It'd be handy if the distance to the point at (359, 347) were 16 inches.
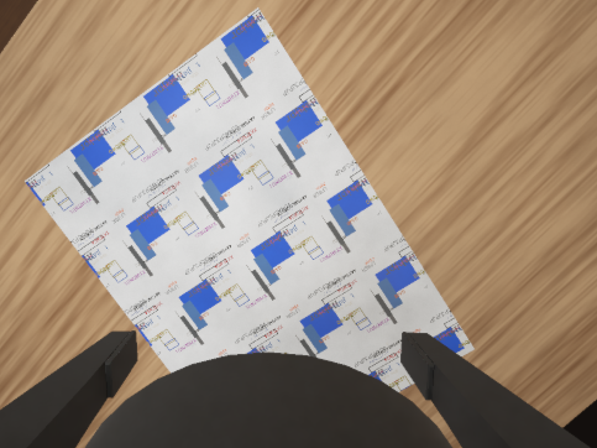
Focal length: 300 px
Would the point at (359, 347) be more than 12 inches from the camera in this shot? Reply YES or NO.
NO.
